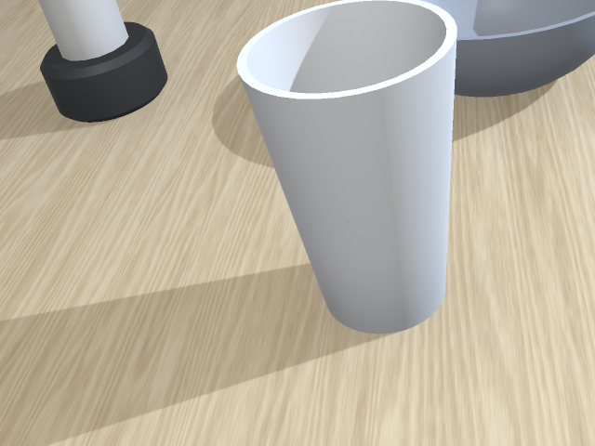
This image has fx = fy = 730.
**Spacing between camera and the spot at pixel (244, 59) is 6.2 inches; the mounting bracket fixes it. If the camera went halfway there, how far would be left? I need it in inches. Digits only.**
3.1

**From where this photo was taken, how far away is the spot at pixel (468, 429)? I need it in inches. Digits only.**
6.3

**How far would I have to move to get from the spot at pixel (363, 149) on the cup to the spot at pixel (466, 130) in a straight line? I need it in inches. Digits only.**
4.6

